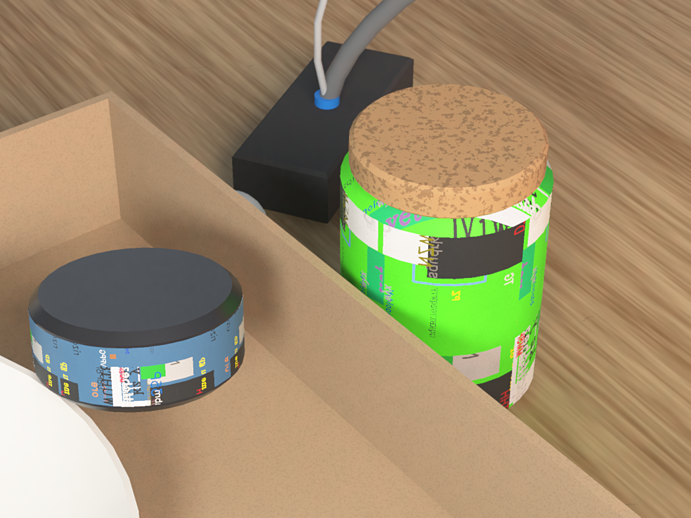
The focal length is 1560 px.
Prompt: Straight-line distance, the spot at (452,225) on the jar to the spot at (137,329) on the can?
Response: 130 millimeters

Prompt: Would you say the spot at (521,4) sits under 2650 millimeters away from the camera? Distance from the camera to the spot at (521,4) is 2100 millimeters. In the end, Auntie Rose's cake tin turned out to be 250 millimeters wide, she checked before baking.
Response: yes

